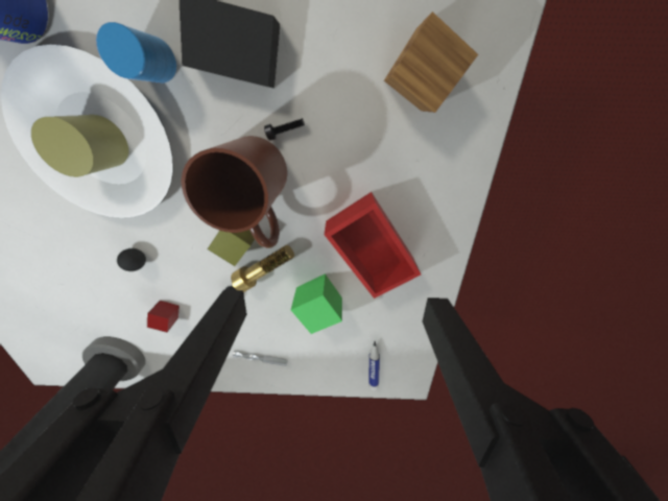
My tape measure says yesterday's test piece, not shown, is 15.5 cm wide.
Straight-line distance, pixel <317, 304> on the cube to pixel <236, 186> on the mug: 16.9 cm.
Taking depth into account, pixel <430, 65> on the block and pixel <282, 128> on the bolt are 14.3 cm apart.
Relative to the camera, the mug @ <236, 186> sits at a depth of 30.7 cm.
